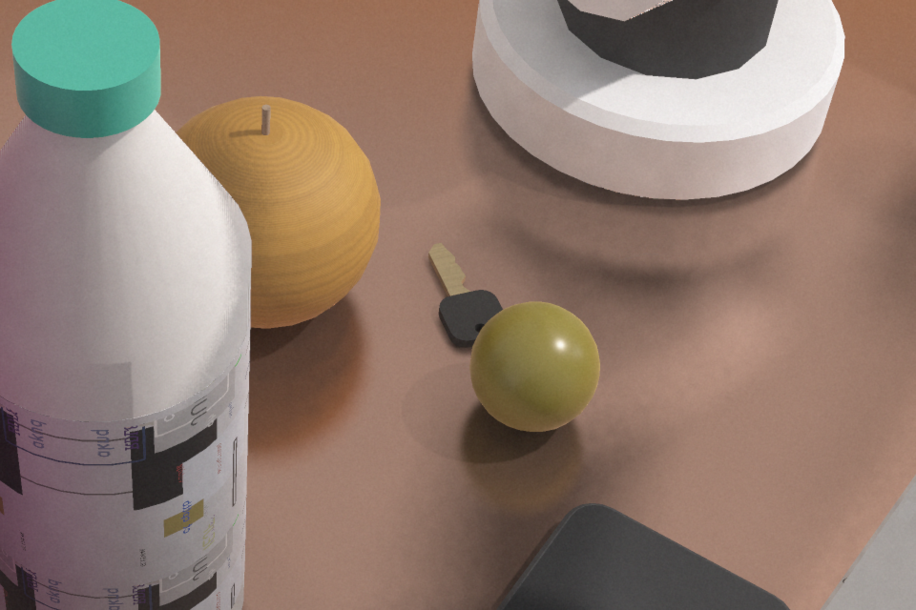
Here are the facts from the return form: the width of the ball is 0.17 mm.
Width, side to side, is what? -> 0.17 mm can't be right. It looks like about 39 mm.
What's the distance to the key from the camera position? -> Approximately 630 mm.
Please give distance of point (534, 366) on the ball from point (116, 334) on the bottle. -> Approximately 181 mm.
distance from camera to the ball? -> Approximately 572 mm.
